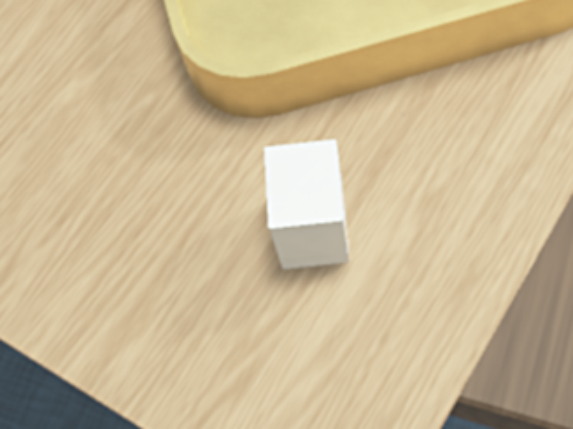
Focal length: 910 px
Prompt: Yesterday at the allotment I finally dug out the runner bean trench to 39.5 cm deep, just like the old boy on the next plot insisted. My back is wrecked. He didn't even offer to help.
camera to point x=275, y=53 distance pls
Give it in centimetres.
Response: 43.9 cm.

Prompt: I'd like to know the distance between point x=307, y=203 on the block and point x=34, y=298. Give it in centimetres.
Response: 13.1 cm.

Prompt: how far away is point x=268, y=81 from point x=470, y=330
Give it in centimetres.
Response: 13.9 cm.

